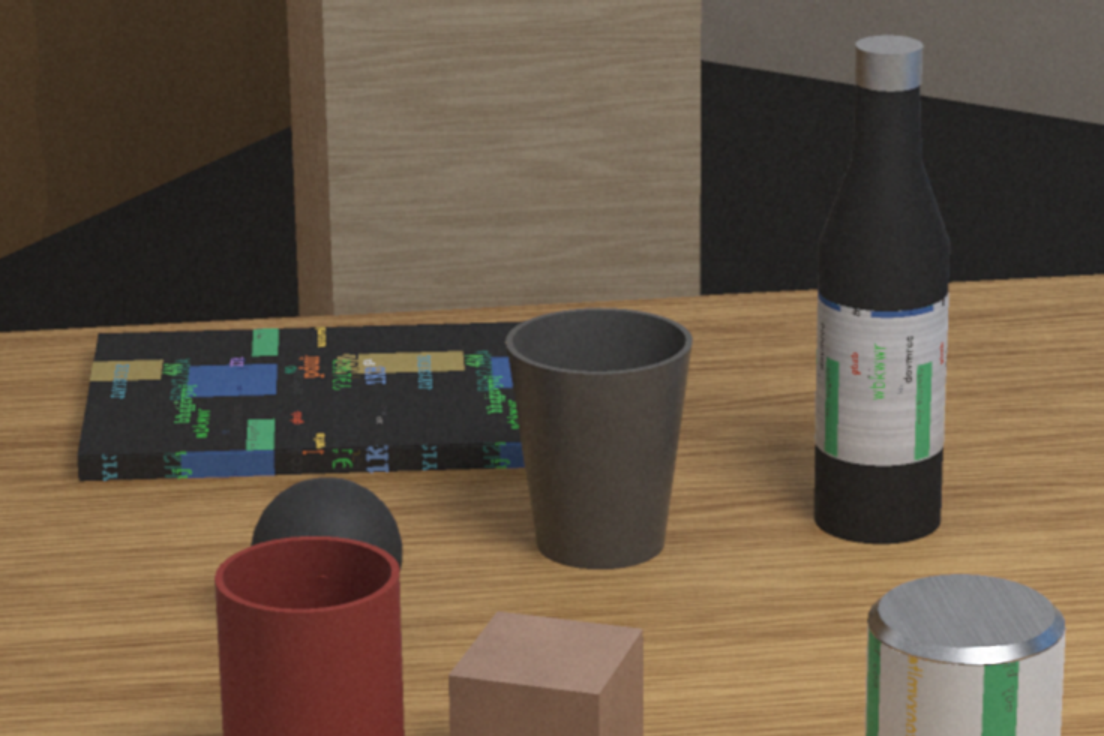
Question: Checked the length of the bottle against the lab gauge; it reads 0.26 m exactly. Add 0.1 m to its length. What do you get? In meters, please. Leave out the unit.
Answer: 0.36

